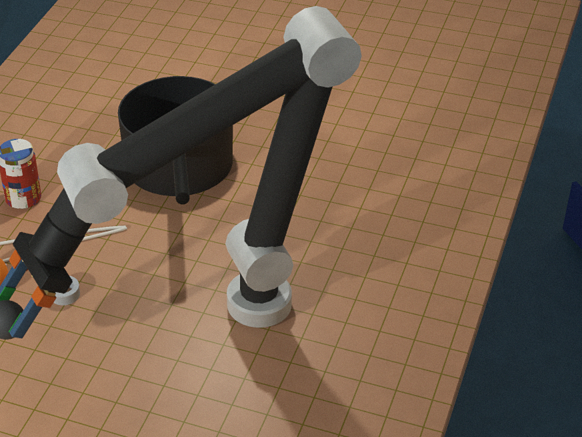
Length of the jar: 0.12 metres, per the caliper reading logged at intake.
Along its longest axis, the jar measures 0.12 metres.
